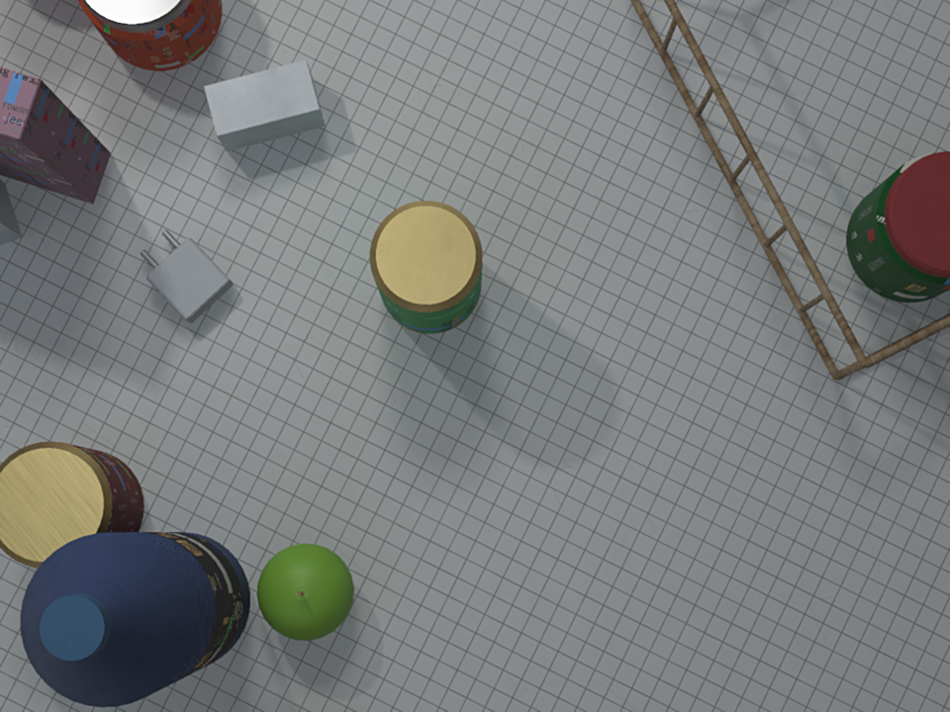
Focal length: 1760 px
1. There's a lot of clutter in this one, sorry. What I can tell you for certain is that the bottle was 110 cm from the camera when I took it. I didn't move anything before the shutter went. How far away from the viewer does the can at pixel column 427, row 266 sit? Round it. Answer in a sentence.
The depth is 132 cm.
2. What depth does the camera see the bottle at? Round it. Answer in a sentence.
You said it's 110 cm.
